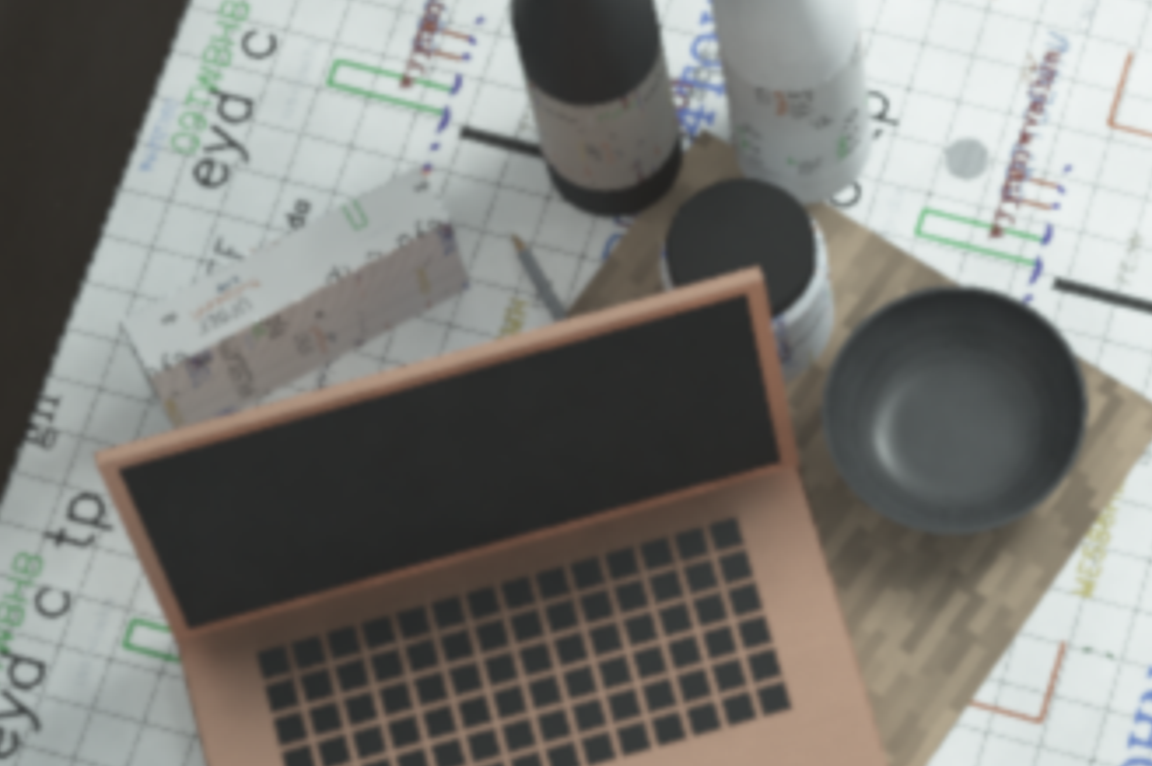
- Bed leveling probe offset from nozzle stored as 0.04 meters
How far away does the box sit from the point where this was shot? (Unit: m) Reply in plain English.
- The box is at a depth of 2.88 meters.
